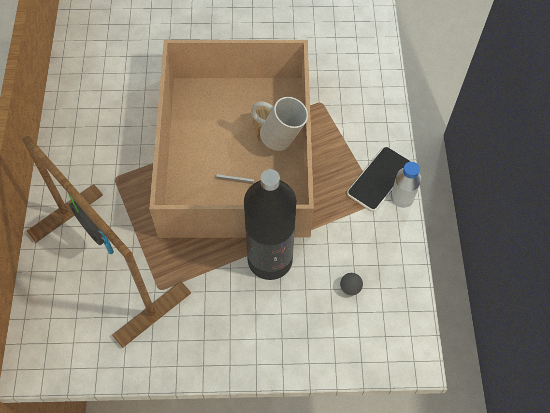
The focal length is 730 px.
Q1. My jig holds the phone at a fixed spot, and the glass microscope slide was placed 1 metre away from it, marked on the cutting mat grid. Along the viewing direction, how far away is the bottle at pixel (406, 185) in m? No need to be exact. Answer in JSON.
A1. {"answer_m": 1.4}

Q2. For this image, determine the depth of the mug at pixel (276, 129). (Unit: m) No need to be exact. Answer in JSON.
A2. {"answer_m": 1.4}

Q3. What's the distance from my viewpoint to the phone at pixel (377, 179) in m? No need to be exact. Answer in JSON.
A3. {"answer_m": 1.5}

